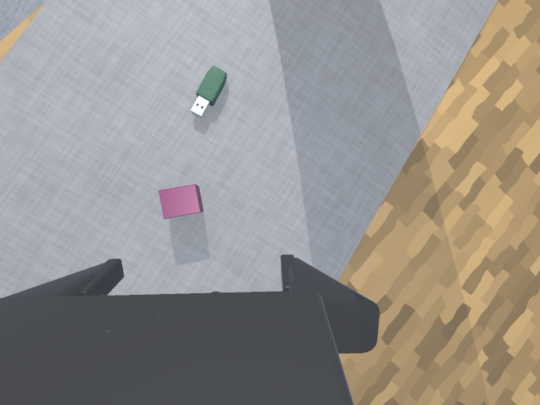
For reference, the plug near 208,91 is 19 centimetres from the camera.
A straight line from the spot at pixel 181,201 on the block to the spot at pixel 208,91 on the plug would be 7.6 centimetres long.
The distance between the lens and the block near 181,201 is 17.3 centimetres.
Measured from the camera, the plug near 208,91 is 19 centimetres away.
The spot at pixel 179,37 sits 19.7 centimetres from the camera.
